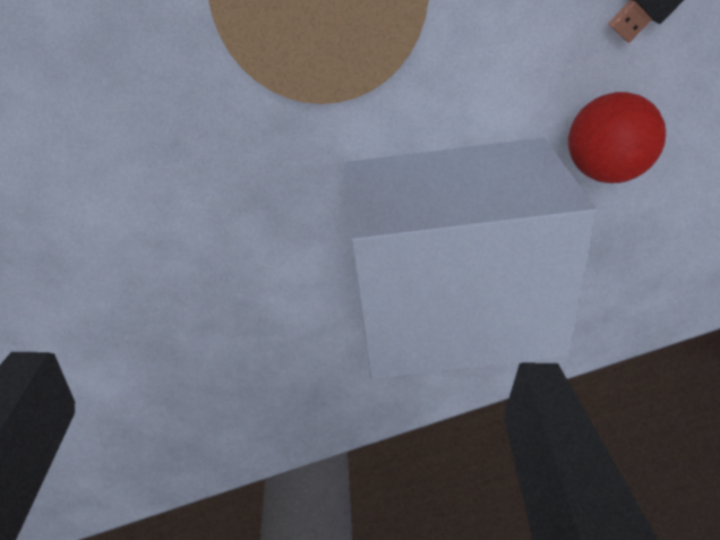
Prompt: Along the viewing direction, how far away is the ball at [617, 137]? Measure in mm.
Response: The depth is 233 mm.

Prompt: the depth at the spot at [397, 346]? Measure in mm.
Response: About 258 mm from the camera.

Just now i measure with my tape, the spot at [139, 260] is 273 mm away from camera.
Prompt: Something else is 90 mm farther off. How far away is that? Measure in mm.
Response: That comes to 363 mm.

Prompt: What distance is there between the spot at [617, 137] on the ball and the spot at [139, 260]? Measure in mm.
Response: I get 217 mm.

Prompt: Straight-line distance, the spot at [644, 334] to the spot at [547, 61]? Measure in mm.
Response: It comes to 182 mm.

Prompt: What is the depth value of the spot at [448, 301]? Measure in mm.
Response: The depth is 221 mm.

